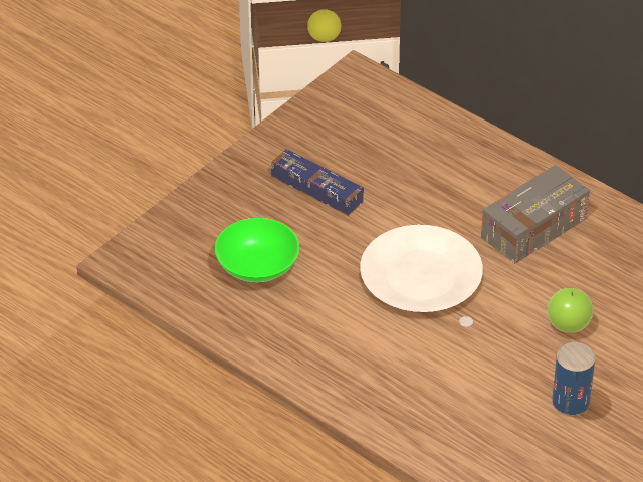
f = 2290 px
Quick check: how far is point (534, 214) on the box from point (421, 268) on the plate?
0.23m

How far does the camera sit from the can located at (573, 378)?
3.89m

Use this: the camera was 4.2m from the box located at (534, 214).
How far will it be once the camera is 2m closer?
2.2m

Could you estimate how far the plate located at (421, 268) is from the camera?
4.2m

